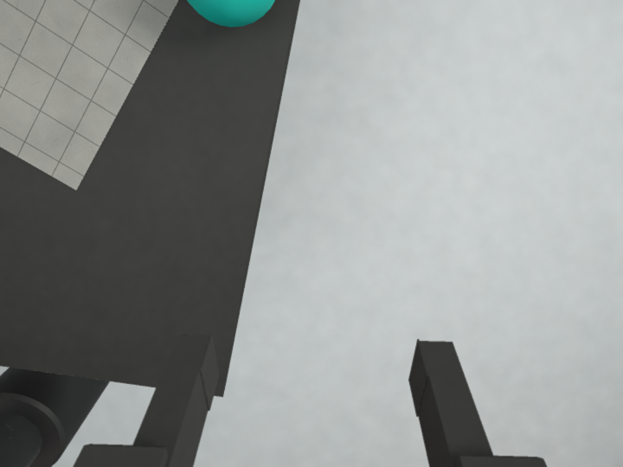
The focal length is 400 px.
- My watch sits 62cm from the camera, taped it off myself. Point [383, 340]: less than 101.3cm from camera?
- nope
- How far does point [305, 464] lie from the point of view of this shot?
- 145.6cm
